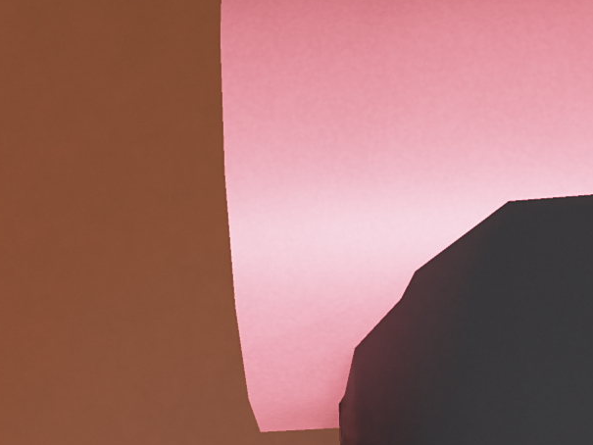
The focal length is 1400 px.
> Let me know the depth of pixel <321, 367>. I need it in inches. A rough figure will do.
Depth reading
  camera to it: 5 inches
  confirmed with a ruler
5
